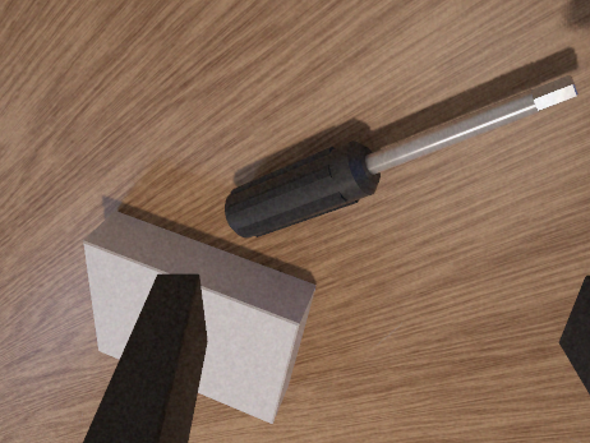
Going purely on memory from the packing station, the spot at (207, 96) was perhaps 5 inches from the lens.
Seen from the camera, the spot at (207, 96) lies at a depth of 7 inches.
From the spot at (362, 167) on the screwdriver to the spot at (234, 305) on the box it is 3 inches.
